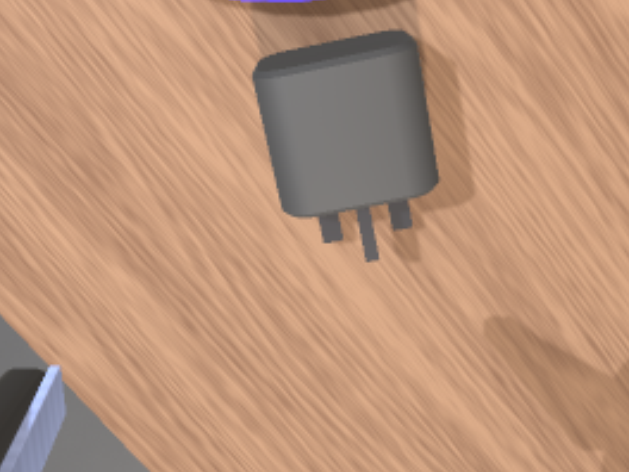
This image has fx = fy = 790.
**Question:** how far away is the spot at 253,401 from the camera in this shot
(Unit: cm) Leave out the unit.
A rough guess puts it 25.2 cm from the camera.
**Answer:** 28.2

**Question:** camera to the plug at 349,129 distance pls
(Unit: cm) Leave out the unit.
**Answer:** 21

